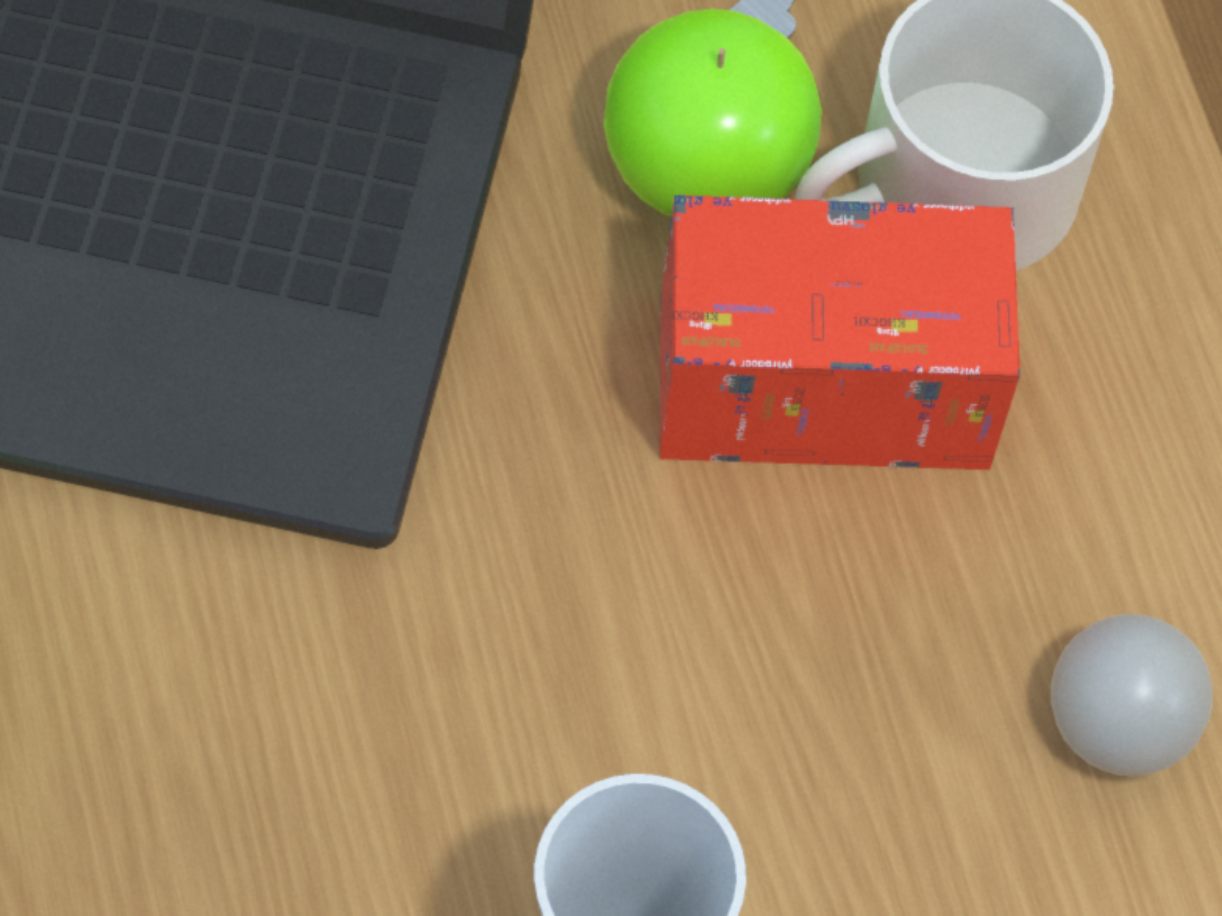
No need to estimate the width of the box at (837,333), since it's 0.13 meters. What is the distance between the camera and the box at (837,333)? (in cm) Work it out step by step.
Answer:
True span = 13.0 cm (your figure)
Endpoints: (661, 326), (1018, 338)
Span in pixels = sqrt((1018 - 661)^2 + (338 - 326)^2) = 357 px
Focal length: about 3920 px
Distance = focal length * true span / span in pixels = 3920 * 13.0 / 357 = 142.7 cm
